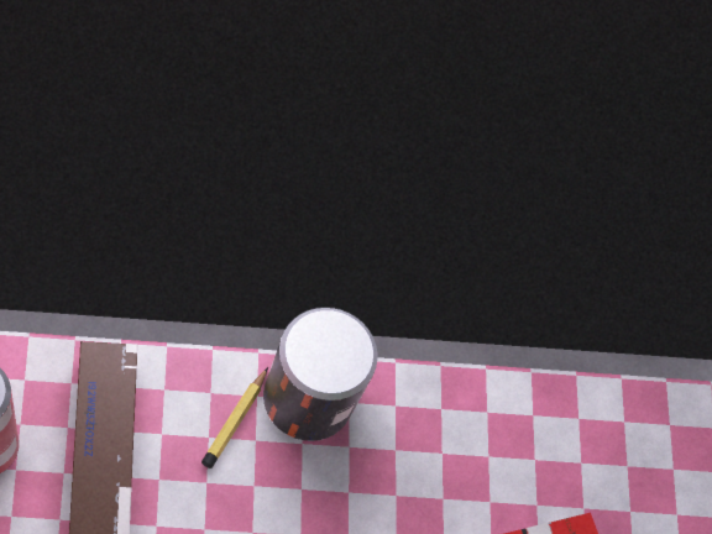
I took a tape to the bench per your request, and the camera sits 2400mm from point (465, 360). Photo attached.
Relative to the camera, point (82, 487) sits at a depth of 1309mm.
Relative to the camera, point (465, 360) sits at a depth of 2400mm.
